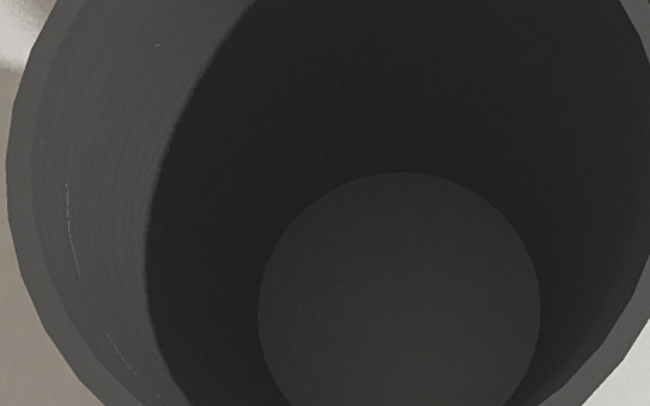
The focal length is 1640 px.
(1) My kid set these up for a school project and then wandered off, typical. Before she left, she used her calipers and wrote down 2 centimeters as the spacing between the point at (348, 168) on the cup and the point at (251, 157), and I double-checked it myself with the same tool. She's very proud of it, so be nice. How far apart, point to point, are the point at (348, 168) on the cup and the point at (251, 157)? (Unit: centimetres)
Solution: 2
